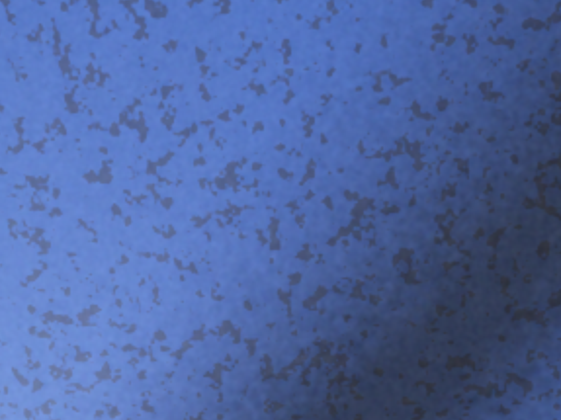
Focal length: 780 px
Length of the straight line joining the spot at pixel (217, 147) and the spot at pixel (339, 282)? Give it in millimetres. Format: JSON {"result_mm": 49}
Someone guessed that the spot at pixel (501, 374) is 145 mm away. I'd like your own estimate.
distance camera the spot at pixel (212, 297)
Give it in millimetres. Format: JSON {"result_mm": 211}
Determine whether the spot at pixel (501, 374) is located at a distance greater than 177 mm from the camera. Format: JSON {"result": true}
